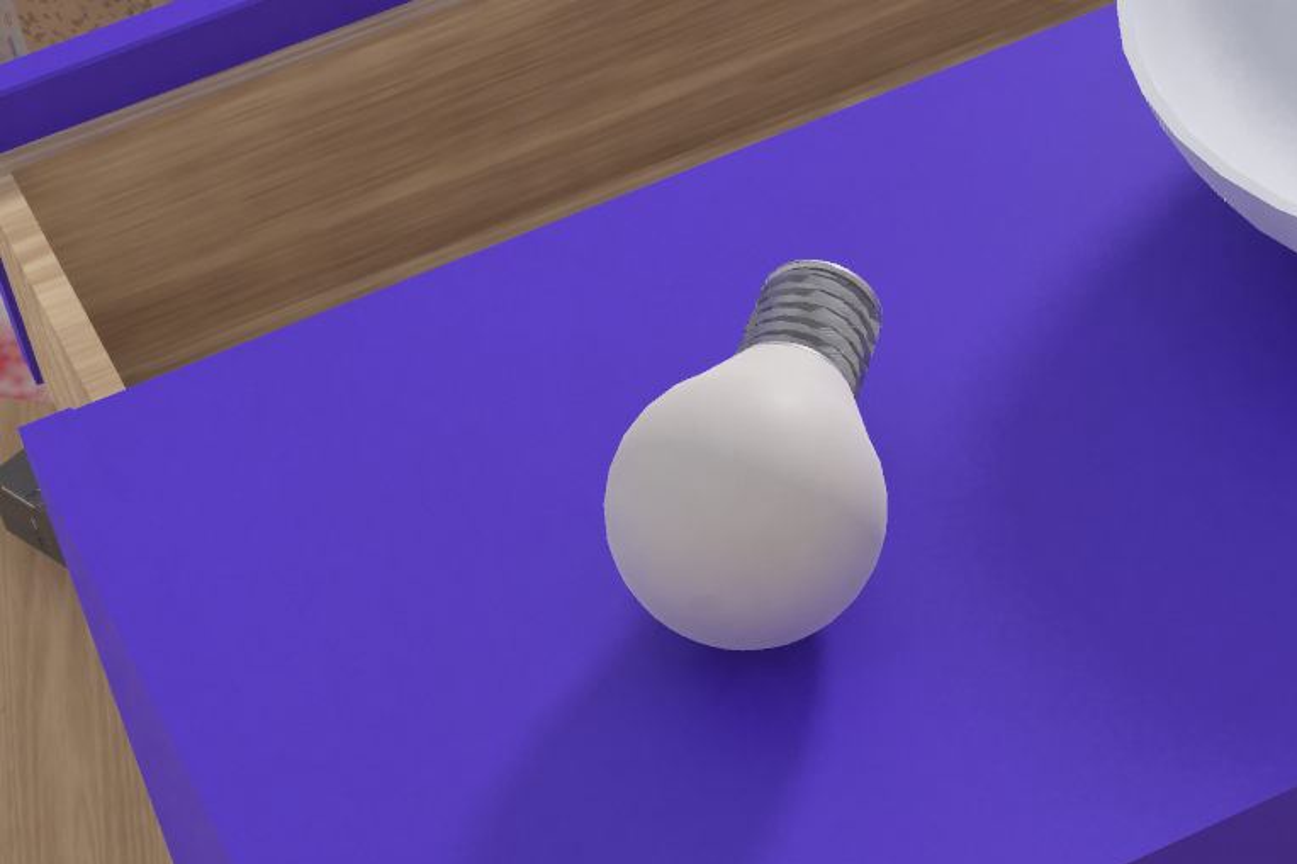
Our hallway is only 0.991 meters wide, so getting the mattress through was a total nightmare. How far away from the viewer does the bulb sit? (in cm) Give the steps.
True span ≈ 4.9 cm
Edge pixels: (613, 459), (875, 452)
Span in the image = sqrt((875 - 613)^2 + (459 - 452)^2) = 262 px
Focal length ≈ 3630 px
Distance = focal length * true span / span in the image = 3630 * 4.9 / 262 = 67.9 cm
